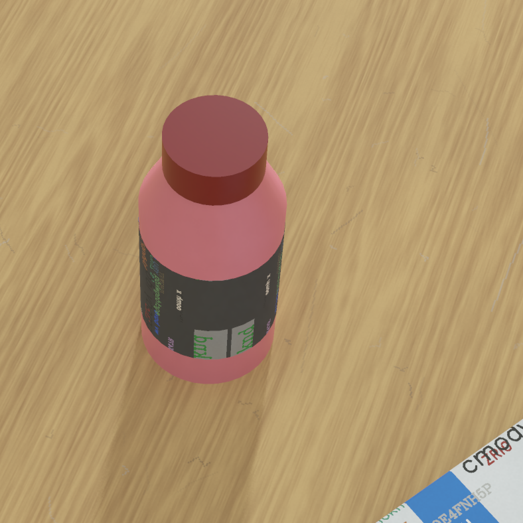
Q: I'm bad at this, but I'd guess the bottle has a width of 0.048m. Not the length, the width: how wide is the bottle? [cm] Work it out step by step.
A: Depth ≈ 47.5 cm
Edge pixels: (139, 239), (283, 239)
Size in the image = 283 - 139 = 144 px
Focal length ≈ 1600 px
Actual size = depth · size in the image / focal length = 47.5 · 144 / 1600 = 4.3 cm
